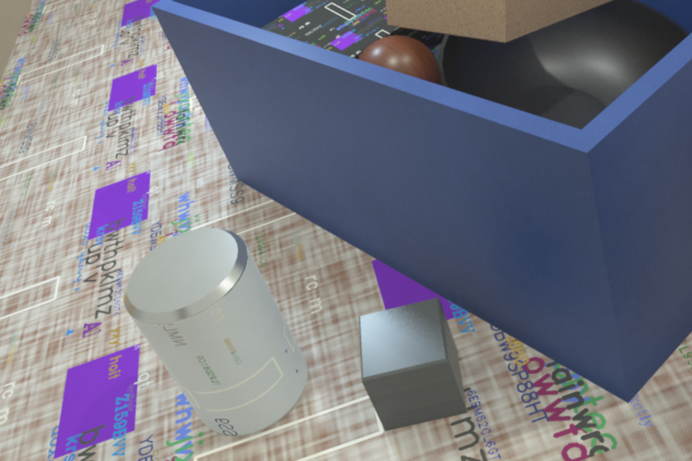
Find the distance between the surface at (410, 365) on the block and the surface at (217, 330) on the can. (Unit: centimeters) approx. 10.5 cm
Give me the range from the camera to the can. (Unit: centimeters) approx. 44.5 cm
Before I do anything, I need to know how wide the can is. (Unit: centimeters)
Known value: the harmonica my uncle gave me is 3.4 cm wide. approx. 7.1 cm
